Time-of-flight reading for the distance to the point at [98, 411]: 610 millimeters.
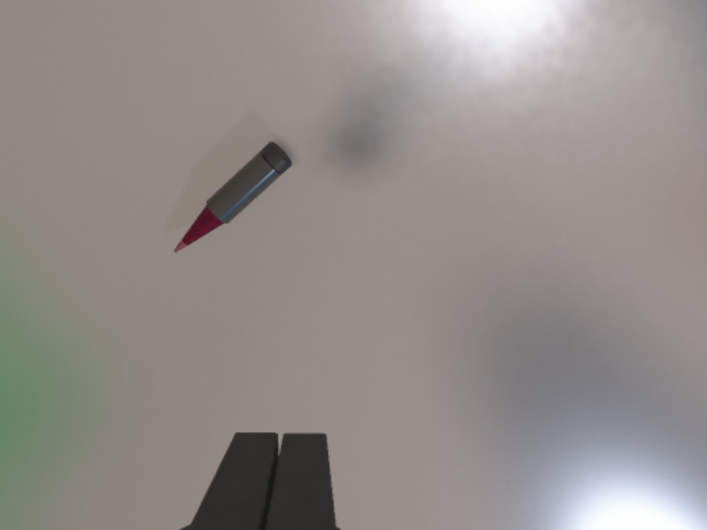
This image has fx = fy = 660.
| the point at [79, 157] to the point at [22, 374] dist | 211 millimeters |
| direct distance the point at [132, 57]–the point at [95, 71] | 32 millimeters |
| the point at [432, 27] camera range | 518 millimeters |
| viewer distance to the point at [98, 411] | 610 millimeters |
